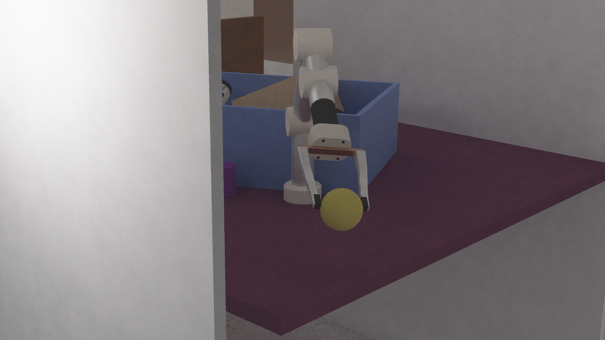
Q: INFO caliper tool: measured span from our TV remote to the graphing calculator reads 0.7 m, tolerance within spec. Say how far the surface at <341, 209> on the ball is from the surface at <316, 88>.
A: roughly 0.29 m
